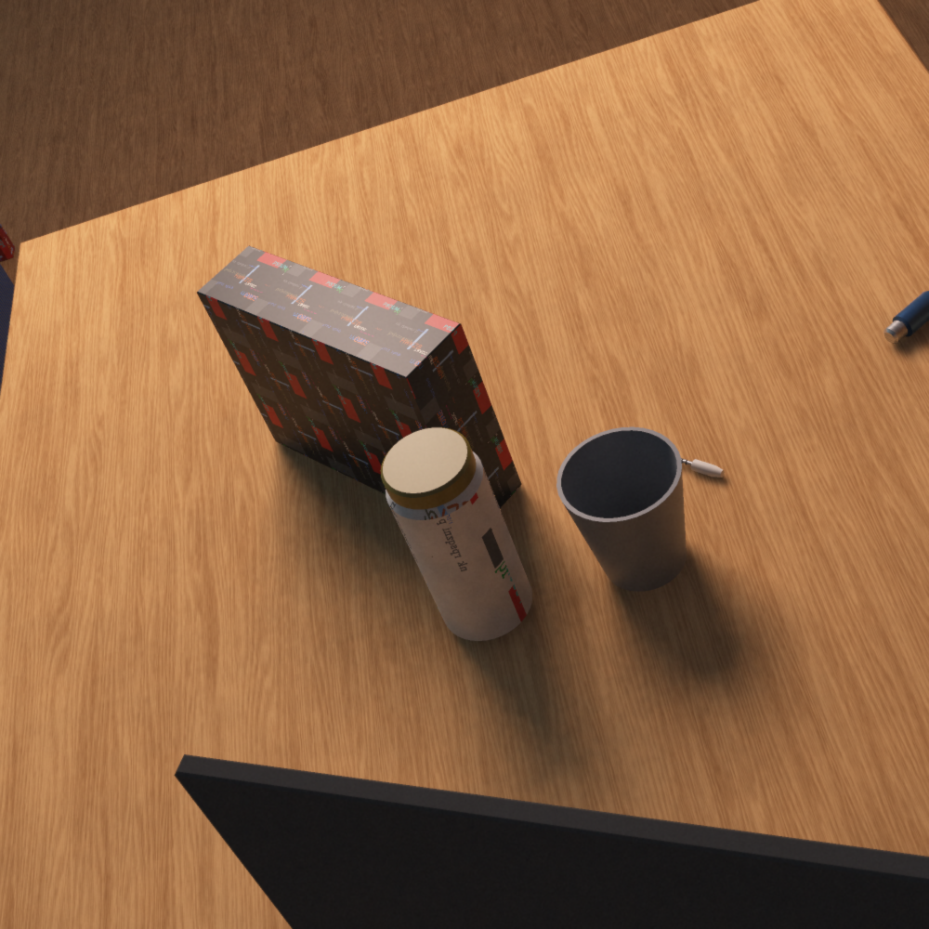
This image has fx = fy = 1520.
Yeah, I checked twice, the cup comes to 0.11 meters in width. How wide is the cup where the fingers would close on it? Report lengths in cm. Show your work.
True span = 11.0 cm, as given
Answer: 11.0 cm
